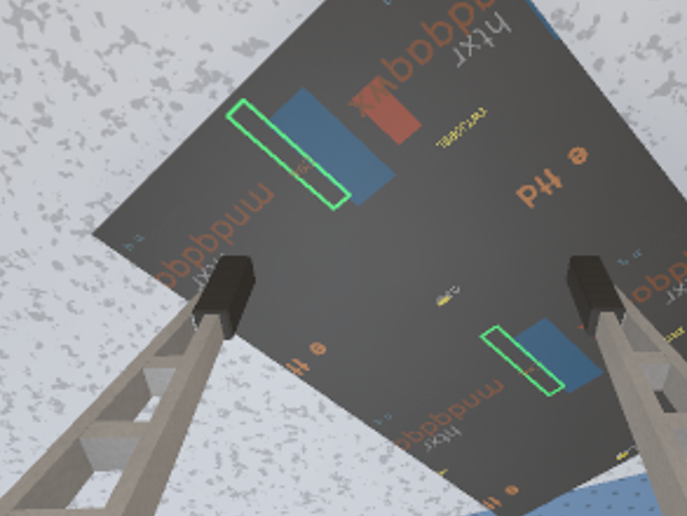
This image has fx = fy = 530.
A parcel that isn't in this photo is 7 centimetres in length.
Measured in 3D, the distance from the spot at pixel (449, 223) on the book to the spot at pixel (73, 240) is 11 centimetres.
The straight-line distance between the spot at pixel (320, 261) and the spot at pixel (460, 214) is 4 centimetres.
